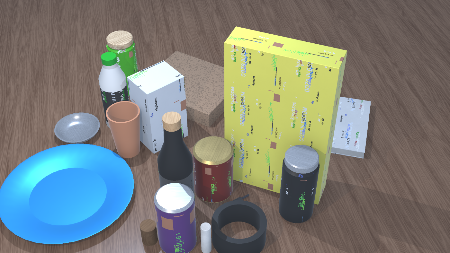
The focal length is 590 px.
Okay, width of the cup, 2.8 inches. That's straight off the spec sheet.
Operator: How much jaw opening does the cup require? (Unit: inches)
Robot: 2.8
